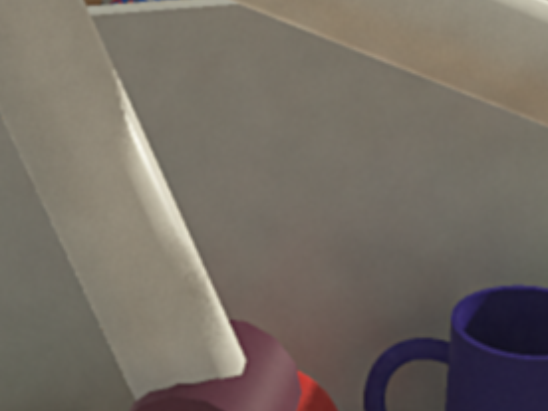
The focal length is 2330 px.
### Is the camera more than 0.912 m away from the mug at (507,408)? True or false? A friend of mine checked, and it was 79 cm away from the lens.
False

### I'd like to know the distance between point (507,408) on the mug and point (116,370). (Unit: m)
0.143 m

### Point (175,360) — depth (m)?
0.606 m

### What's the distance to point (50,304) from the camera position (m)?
0.816 m

